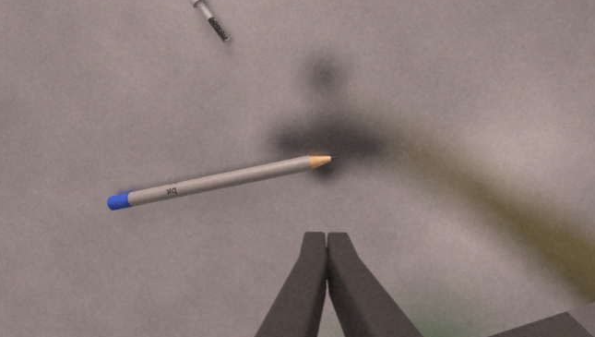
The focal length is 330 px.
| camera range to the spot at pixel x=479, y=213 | 20 centimeters. |
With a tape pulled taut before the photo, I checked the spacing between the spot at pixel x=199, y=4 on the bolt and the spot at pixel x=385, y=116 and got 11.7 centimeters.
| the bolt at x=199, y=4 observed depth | 17.6 centimeters. |
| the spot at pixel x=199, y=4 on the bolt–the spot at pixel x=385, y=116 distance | 11.7 centimeters. |
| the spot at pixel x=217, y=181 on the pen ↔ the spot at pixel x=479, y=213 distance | 16.3 centimeters. |
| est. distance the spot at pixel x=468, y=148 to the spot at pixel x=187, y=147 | 16.8 centimeters. |
